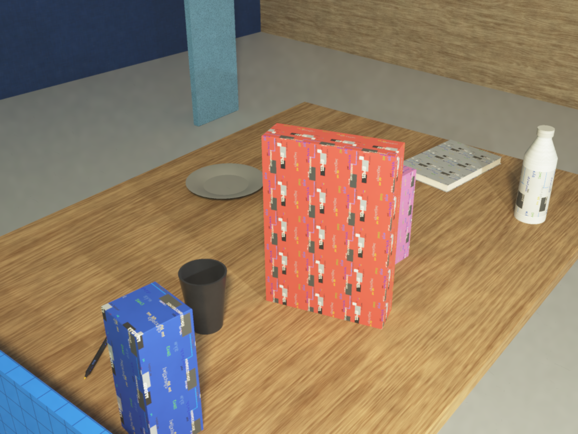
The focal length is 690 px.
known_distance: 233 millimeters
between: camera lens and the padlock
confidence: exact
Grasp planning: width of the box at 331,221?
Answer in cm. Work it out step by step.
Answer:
Distance from the camera: about 101.4 cm
Edges: (264, 220), (397, 231)
Size in the image = sqrt((397 - 264)^2 + (231 - 220)^2) = 133 px
Real size = distance from the camera * size in the image / focal length = 101.4 * 133 / 690 = 19.5 cm
